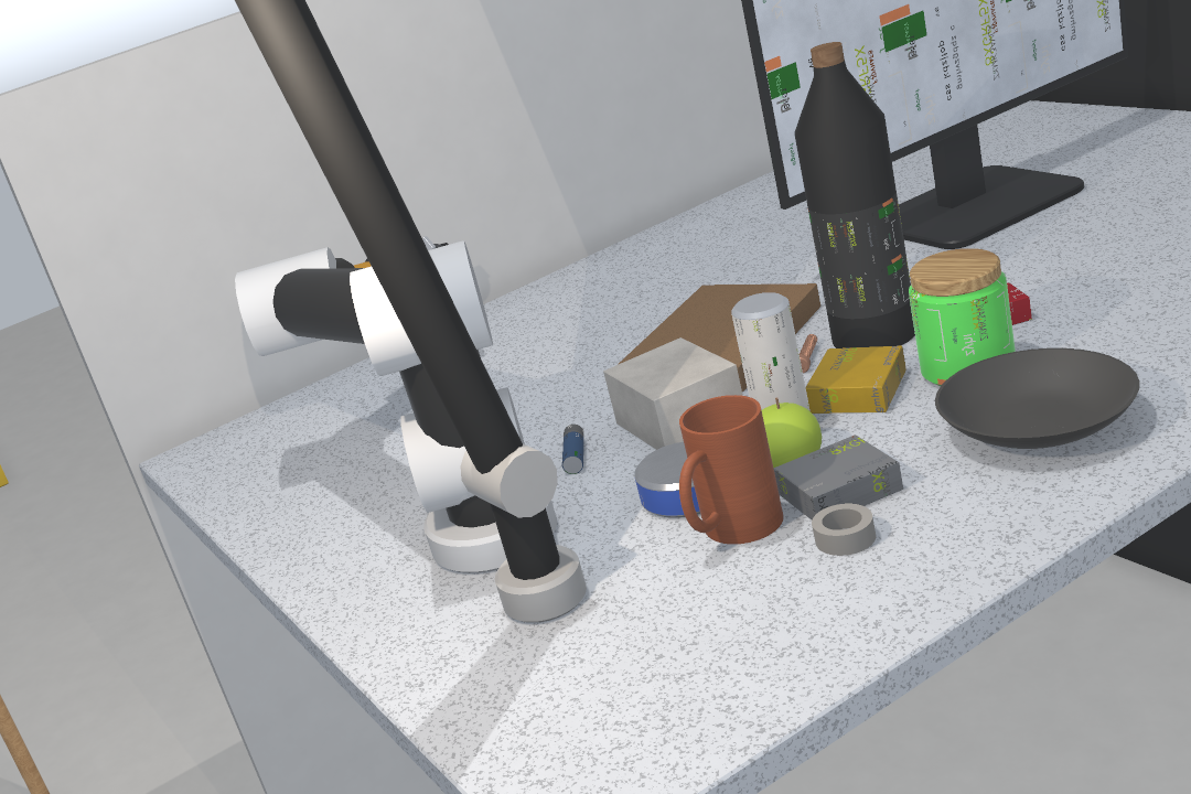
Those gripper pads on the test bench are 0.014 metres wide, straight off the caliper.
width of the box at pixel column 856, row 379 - 0.09 metres
